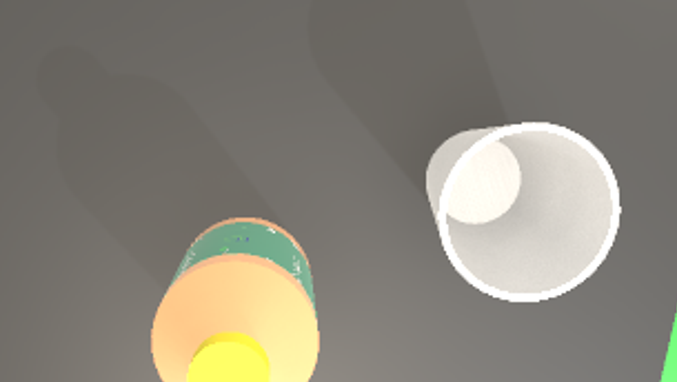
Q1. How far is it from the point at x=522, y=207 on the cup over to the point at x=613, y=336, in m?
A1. 0.093 metres.

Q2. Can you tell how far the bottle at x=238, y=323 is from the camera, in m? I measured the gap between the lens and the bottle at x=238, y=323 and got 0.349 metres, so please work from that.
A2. 0.349 metres.

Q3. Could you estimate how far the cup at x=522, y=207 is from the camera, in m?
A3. 0.466 metres.

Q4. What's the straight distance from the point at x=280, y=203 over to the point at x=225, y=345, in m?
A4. 0.156 metres.

